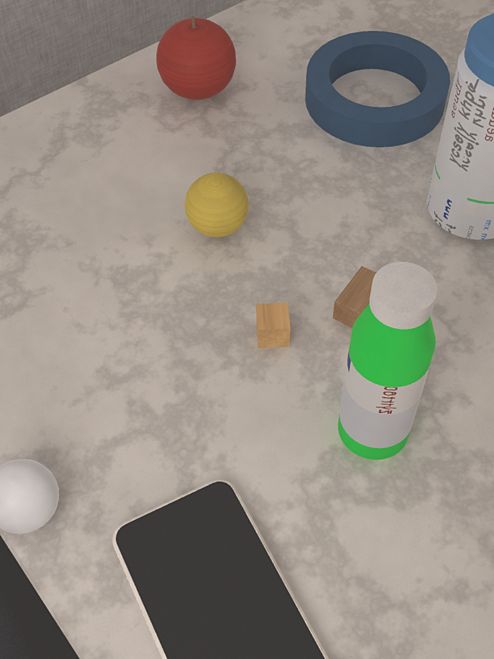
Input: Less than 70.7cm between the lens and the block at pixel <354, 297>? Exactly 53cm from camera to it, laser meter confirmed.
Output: yes
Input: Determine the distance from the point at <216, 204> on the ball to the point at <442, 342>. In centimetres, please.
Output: about 17cm
